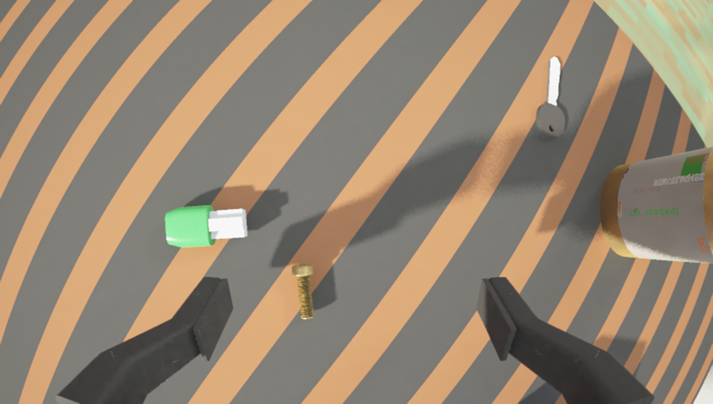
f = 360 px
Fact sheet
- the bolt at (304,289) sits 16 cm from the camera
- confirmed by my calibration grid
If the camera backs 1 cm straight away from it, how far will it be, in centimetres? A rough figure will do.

17 cm

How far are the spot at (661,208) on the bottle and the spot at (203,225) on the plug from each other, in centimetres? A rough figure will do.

23 cm

